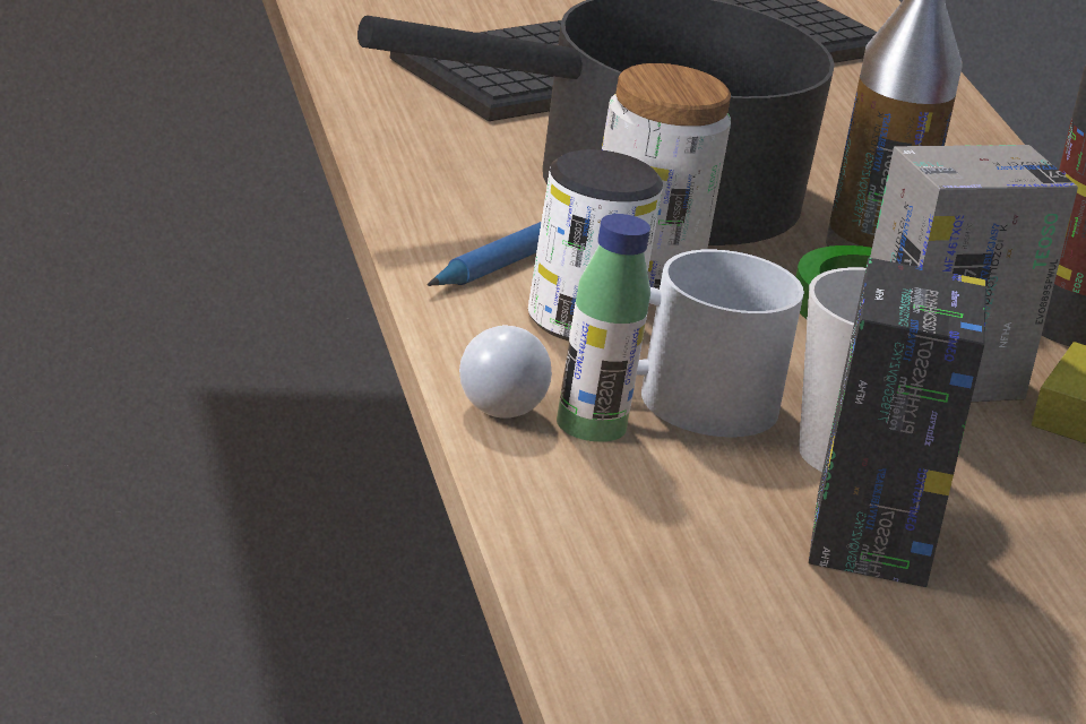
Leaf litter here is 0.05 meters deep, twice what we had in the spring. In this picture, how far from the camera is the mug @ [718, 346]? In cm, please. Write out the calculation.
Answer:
Real size: about 8.7 cm
Edge pixels: (653, 329), (790, 357)
Size in the image = sqrt((790 - 653)^2 + (357 - 329)^2) = 140 px
Focal length: about 2900 px
Distance = focal length * real size / size in the image = 2900 * 8.7 / 140 = 180.2 cm
